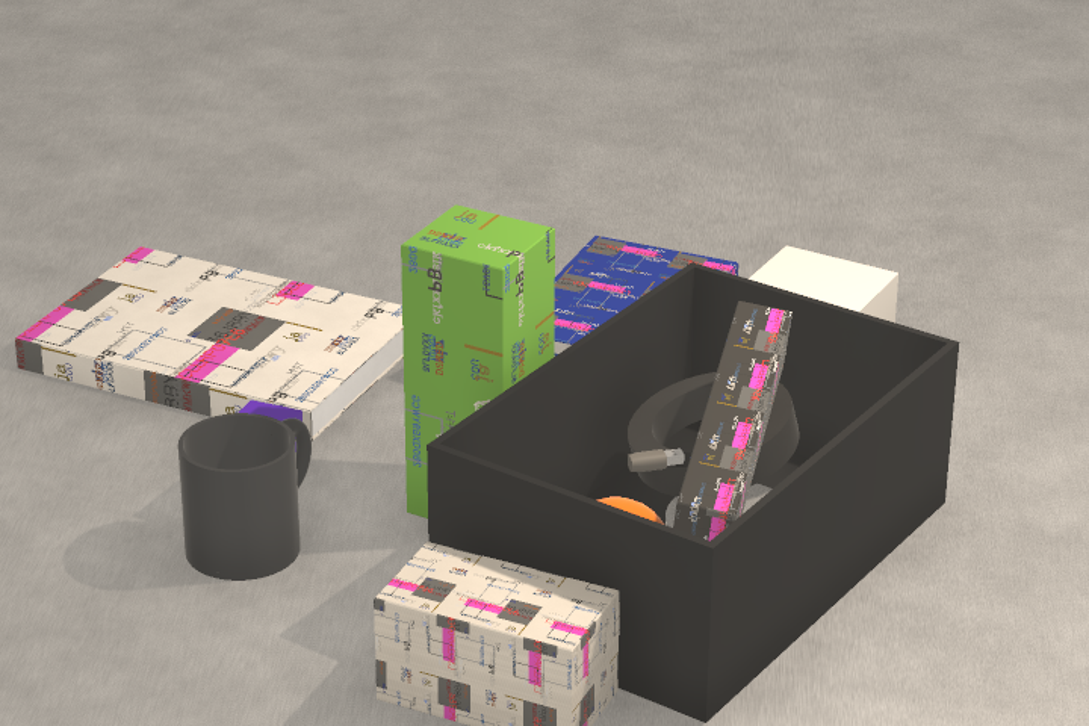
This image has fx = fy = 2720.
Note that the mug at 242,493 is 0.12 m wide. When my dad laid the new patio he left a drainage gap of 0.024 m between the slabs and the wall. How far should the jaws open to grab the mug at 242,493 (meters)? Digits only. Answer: 0.12
